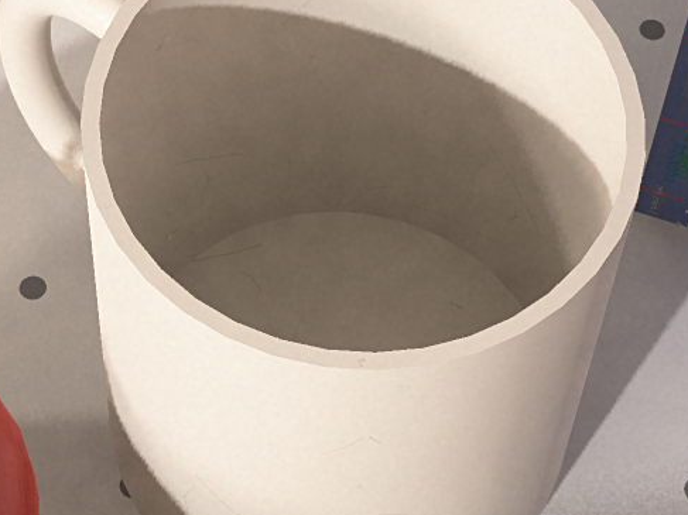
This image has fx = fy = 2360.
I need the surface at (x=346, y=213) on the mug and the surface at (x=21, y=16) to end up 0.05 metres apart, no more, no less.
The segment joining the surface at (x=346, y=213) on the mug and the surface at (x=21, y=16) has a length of 0.09 metres.
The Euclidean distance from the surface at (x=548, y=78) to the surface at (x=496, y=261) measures 0.07 metres.
